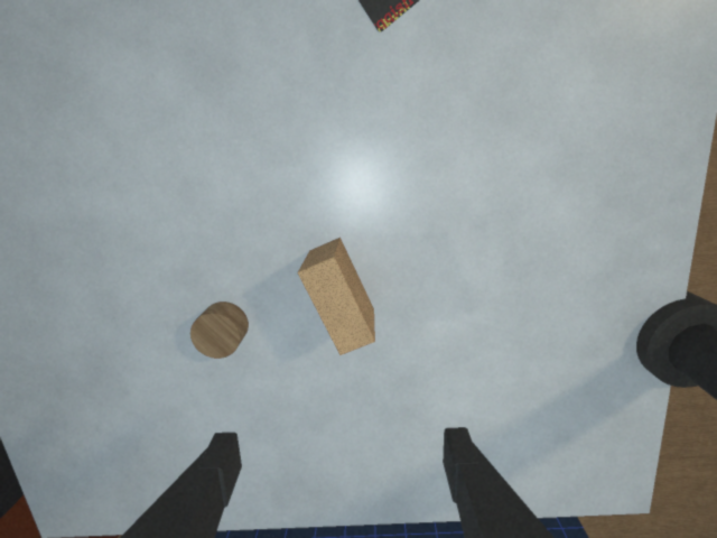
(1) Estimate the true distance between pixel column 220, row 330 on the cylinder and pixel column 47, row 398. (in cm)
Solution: 23.9 cm
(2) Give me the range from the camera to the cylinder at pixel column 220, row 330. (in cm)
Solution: 38.5 cm
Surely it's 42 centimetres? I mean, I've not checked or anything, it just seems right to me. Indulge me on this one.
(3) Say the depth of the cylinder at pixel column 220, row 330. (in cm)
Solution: 38.5 cm
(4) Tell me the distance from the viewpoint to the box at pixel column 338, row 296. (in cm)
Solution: 32.8 cm
